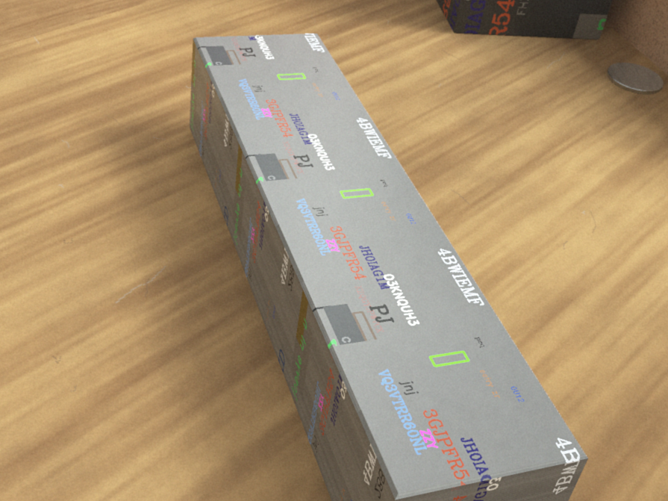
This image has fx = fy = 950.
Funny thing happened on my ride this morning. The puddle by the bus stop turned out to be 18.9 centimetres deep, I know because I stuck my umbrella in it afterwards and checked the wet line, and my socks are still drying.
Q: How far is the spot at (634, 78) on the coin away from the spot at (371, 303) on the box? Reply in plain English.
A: The Euclidean distance from the spot at (634, 78) on the coin to the spot at (371, 303) on the box measures 24.9 centimetres.
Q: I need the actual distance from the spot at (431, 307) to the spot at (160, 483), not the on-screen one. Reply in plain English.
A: The distance from the spot at (431, 307) to the spot at (160, 483) is 7.9 centimetres.
